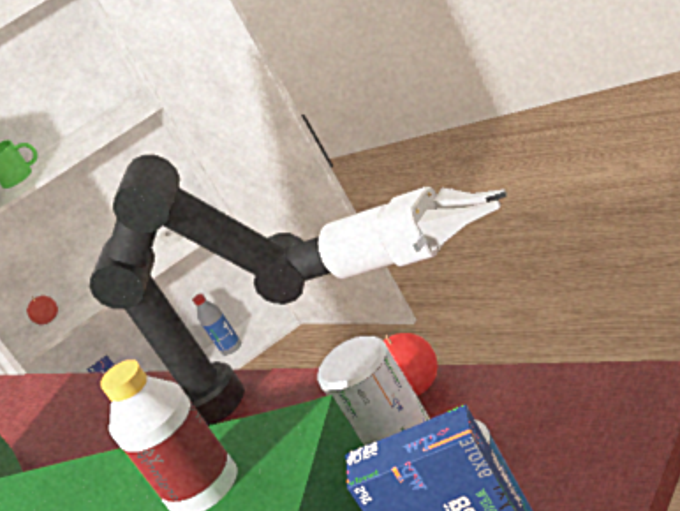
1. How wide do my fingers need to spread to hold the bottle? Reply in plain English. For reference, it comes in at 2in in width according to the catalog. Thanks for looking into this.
2in wide.
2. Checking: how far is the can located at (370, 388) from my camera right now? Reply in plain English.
The depth is 42in.
